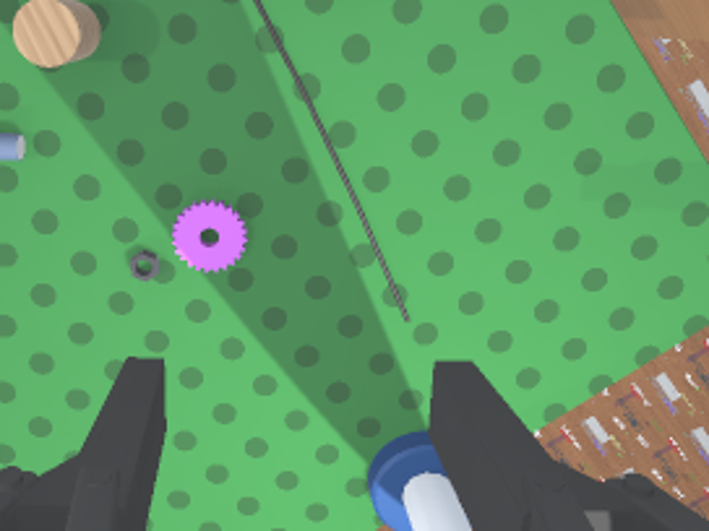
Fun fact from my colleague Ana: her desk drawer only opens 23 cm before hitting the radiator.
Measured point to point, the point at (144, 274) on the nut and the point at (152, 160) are 8.5 cm apart.
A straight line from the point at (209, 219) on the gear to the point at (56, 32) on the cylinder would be 16.3 cm long.
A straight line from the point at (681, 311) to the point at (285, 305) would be 30.1 cm long.
